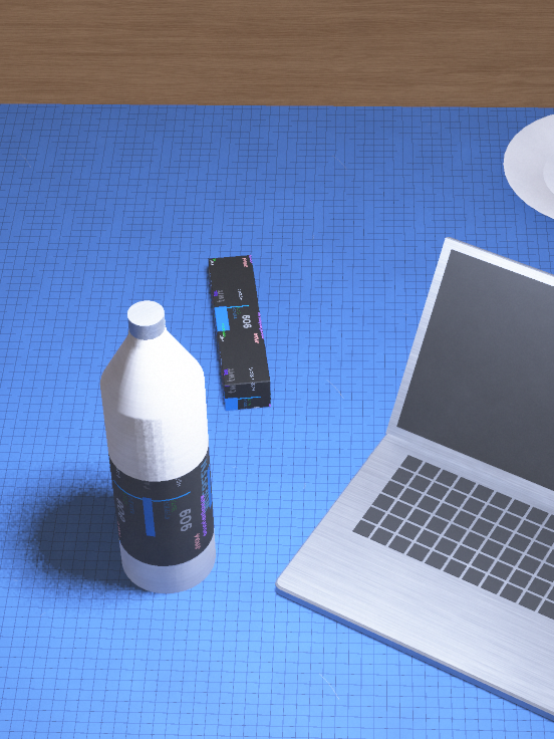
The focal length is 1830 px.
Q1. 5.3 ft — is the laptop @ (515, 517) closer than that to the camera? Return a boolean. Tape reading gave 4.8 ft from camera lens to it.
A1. True

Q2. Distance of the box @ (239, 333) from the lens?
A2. 5.2 ft.

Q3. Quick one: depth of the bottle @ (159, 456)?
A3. 4.3 ft.

